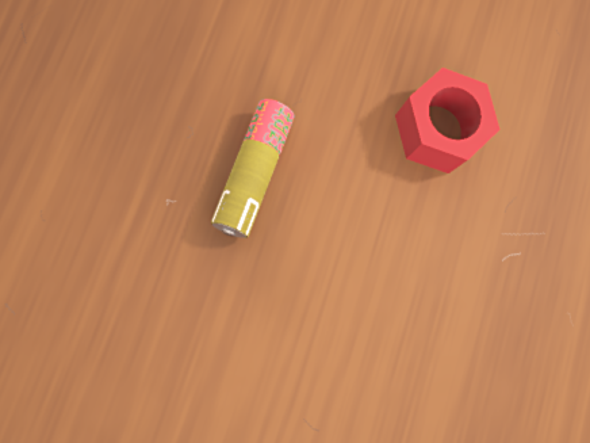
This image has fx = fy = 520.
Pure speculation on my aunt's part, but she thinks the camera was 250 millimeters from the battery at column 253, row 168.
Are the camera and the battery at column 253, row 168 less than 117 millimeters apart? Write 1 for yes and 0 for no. 0
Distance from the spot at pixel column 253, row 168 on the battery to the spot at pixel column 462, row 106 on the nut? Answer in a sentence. The straight-line distance between the spot at pixel column 462, row 106 on the nut and the spot at pixel column 253, row 168 on the battery is 89 millimeters.
